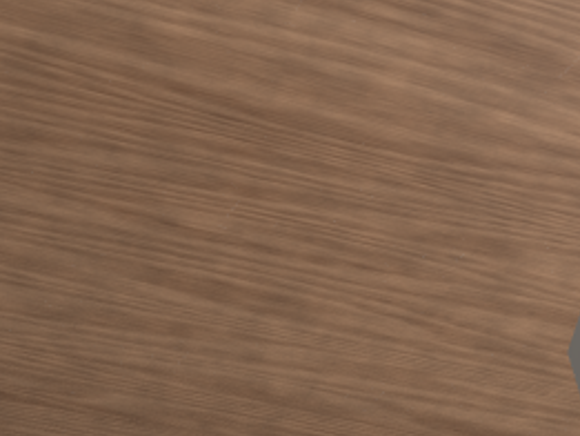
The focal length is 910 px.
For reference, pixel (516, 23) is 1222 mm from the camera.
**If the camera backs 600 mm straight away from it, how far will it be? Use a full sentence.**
It works out to 1822 mm.

